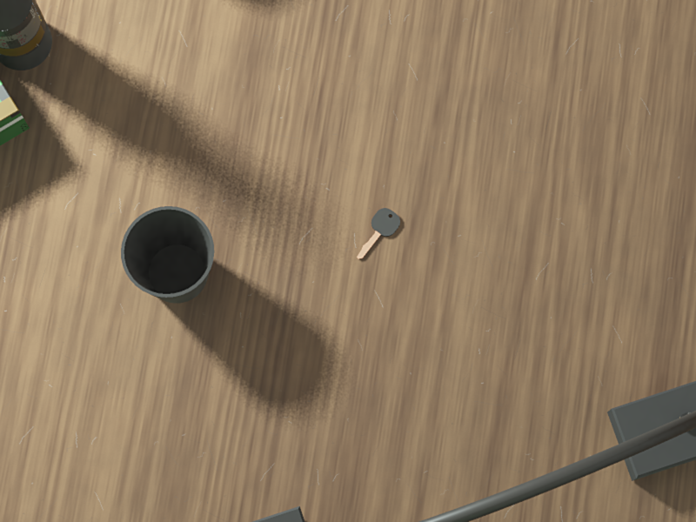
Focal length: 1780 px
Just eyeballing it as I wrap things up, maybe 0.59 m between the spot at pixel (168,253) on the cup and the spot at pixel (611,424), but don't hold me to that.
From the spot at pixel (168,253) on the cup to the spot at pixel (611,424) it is 0.46 m.
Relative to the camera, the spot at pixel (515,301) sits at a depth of 1.72 m.
